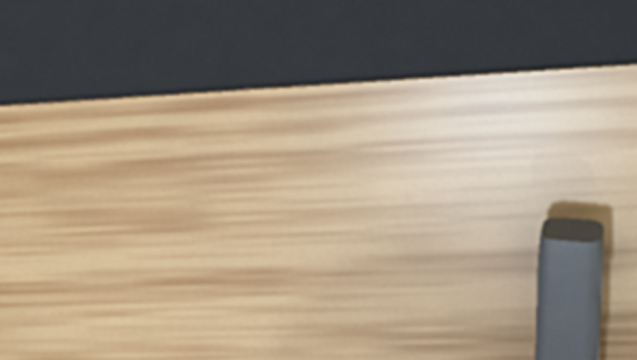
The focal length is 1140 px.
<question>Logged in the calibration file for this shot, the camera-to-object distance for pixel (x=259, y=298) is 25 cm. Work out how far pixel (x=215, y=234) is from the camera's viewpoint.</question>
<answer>Depth: 24.6 cm.</answer>
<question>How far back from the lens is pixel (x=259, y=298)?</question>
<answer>25 cm.</answer>
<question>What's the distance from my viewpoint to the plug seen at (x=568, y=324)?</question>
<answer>It's 21.9 cm away.</answer>
